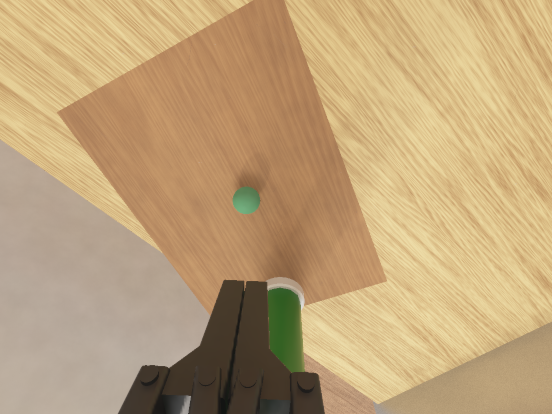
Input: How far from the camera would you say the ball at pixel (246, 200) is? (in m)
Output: I'd estimate 0.408 m.
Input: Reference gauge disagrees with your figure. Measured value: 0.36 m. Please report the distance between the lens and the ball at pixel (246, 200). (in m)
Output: 0.36 m from the camera.
